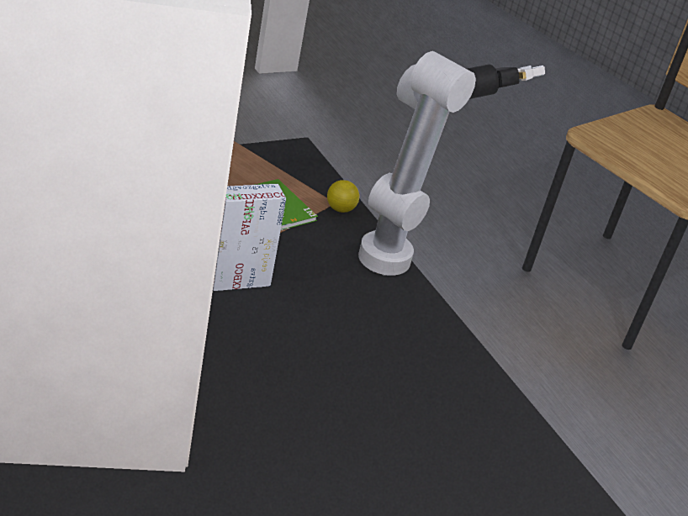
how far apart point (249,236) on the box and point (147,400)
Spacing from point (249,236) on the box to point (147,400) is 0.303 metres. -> 0.303 metres
